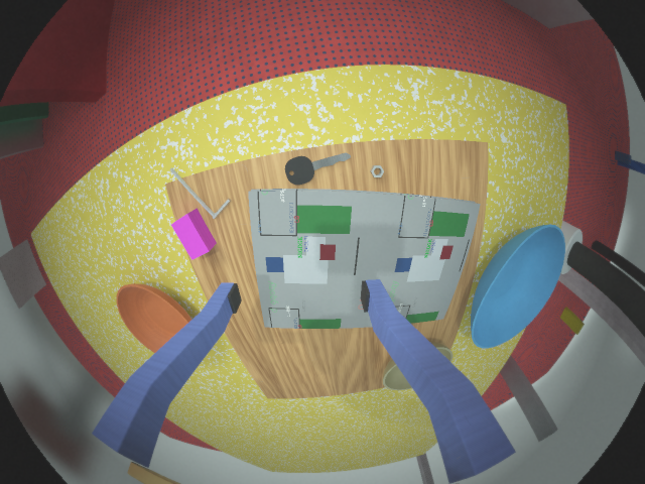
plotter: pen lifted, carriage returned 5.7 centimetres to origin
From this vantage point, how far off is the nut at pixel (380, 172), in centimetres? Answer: 17.1
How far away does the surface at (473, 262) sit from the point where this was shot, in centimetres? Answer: 21.5
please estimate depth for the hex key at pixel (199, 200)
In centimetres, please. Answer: 17.2
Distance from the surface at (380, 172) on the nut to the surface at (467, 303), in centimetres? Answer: 21.4
